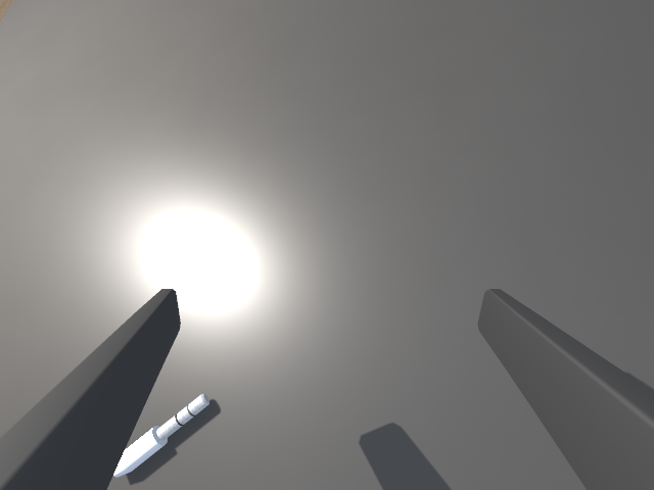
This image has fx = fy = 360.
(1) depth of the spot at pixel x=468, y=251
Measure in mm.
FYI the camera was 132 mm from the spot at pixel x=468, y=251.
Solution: 132 mm
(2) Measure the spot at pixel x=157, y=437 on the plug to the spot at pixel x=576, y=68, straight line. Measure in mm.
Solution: Around 213 mm
